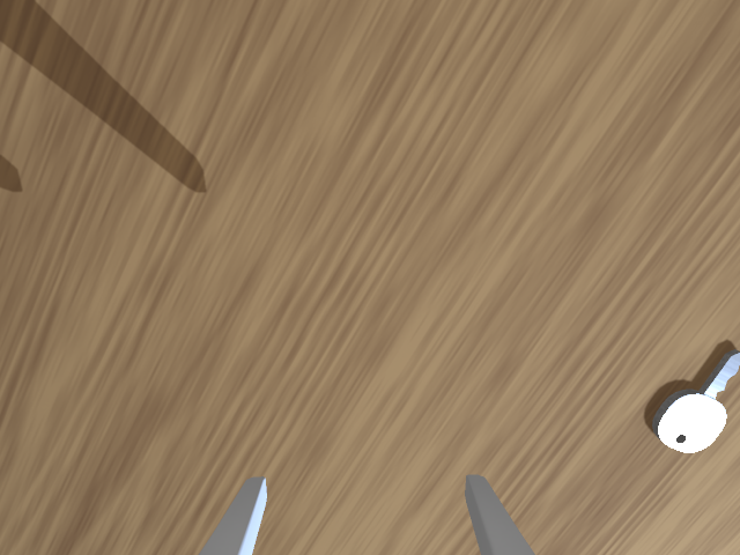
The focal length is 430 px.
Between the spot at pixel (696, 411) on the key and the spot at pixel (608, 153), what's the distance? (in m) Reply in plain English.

They're about 0.109 m apart.

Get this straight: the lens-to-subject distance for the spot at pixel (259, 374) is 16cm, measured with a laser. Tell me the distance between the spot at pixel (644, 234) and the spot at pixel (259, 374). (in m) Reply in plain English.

It comes to 0.144 m.

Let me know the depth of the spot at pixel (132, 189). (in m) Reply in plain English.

Depth: 0.143 m.

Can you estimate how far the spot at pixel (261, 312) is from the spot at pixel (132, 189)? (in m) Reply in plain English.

It comes to 0.059 m.

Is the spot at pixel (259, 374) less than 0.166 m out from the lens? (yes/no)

yes

